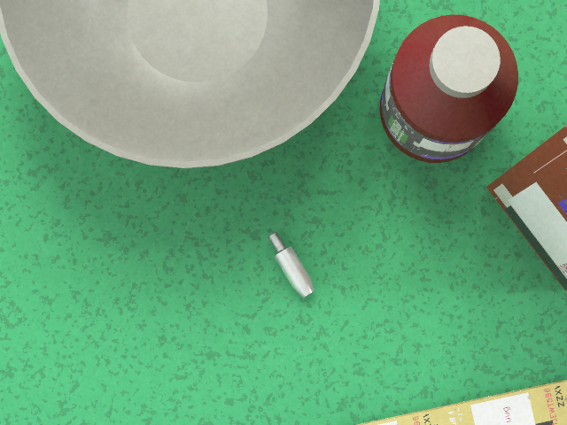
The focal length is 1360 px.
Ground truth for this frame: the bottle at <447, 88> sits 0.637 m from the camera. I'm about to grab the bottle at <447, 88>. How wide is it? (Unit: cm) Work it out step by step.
Distance from the camera ≈ 63.7 cm, as given
Edges: (401, 45), (490, 130)
Apparent span = √((490 - 401)² + (130 - 45)²) = 123 px
Actual span = distance from the camera · apparent span / focal length = 63.7 · 123 / 1360 = 5.8 cm
